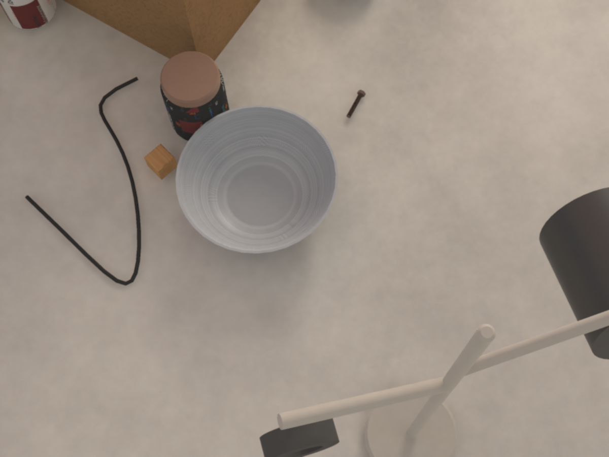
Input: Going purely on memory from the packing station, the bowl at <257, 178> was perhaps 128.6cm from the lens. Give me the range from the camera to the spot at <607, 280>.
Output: 59.2cm from the camera.
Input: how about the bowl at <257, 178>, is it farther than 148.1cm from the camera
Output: No
